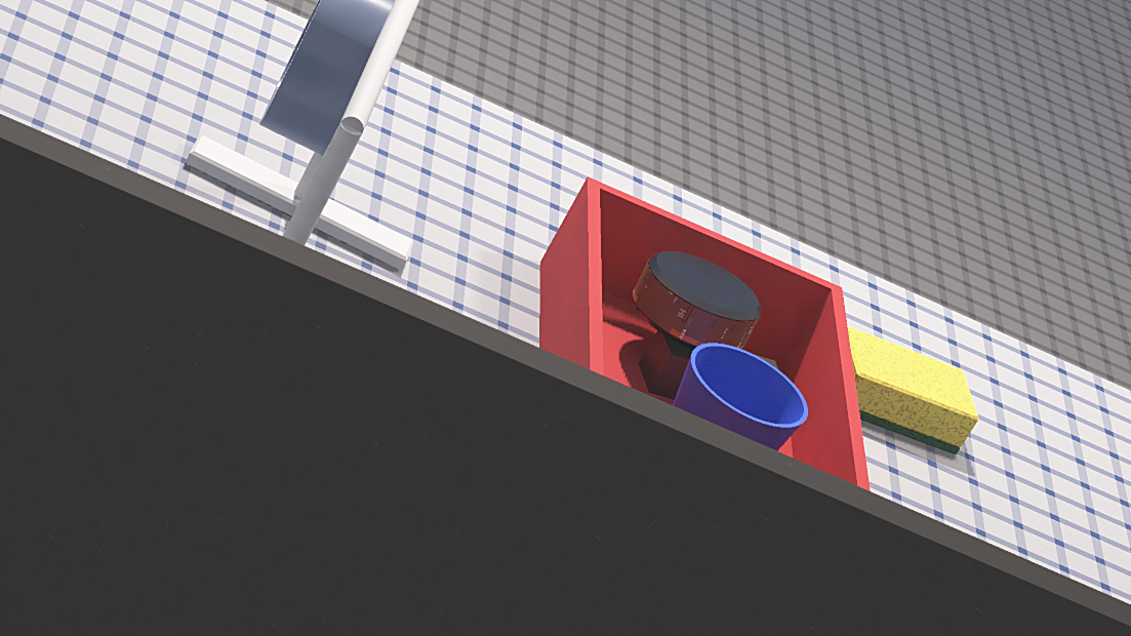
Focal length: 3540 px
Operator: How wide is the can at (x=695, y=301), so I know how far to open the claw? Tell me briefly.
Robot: Around 0.08 metres, I'd say.
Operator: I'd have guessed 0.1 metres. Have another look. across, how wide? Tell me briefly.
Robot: roughly 0.08 metres
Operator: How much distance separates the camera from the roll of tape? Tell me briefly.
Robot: I'd say 2.18 metres.
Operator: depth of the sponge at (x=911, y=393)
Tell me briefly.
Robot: Maybe 2.5 metres.
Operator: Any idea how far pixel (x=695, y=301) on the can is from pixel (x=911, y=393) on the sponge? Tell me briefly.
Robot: Estimated: 0.21 metres.
